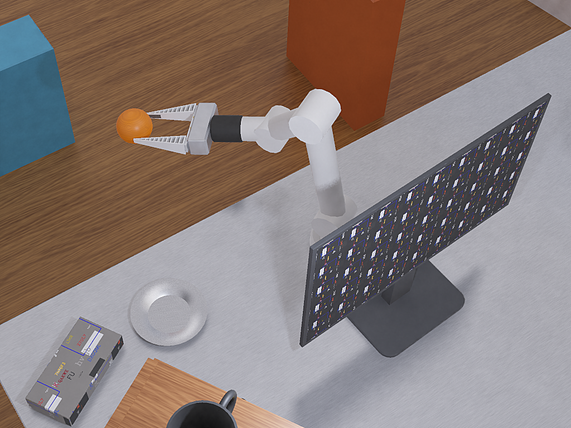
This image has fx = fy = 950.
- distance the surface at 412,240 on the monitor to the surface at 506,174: 9 inches
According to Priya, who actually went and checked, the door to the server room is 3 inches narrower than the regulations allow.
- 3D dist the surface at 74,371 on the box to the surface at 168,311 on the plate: 9 inches
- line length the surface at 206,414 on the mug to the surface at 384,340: 28 inches
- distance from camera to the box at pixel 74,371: 69 inches
